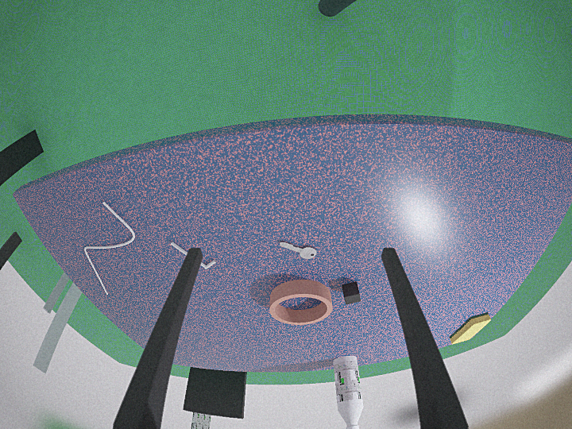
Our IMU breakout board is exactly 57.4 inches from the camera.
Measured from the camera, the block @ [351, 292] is 12.4 inches away.
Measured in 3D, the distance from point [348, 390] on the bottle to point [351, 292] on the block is 13.4 inches.
